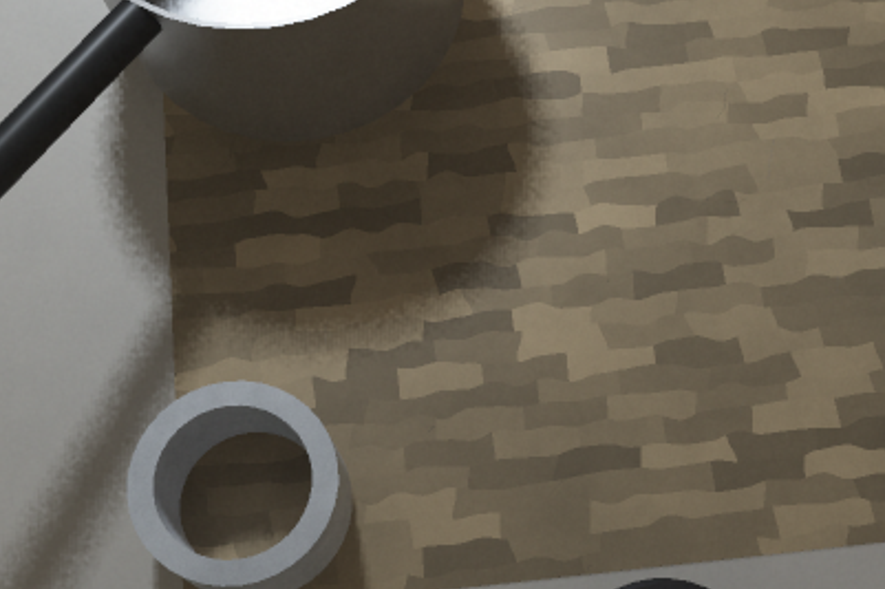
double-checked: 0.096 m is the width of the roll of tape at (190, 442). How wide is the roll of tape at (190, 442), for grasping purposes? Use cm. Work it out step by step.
Actual size ≈ 9.6 cm (your figure)
No estimate is needed, so the answer is 9.6 cm.
